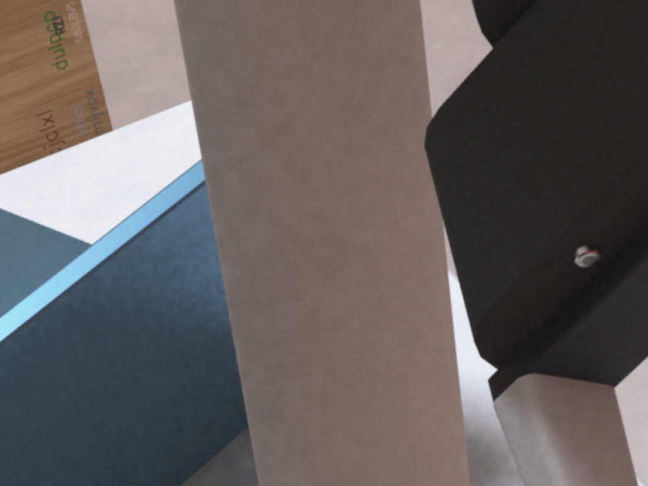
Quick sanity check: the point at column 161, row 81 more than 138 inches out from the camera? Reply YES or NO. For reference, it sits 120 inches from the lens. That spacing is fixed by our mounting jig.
NO
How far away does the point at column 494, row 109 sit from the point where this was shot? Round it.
25 inches
